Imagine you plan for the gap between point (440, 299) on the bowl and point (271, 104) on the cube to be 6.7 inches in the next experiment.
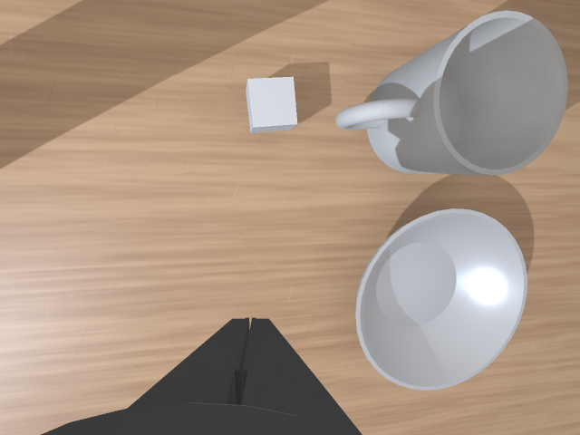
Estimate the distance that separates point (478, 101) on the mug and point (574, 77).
4.4 inches
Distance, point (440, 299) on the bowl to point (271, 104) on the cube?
8.2 inches
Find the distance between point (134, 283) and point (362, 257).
6.6 inches
